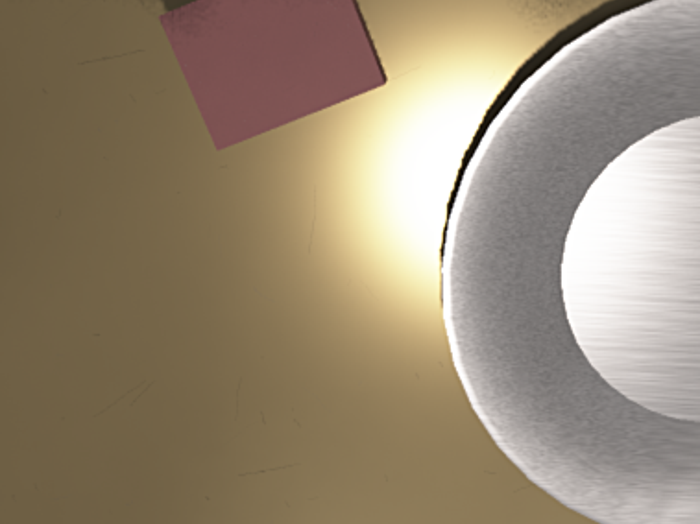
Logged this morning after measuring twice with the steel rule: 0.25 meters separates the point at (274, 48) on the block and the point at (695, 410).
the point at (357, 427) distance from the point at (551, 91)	0.18 meters
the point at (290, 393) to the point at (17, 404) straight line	0.127 meters
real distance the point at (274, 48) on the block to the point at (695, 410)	0.25 meters
